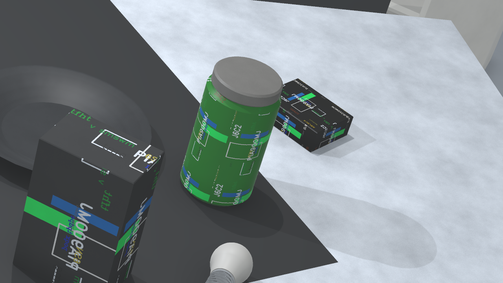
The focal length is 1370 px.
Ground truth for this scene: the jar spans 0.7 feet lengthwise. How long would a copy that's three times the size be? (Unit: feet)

2.1

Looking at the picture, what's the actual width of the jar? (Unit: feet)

0.3

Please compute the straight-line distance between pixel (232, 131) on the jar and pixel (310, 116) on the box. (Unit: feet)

1

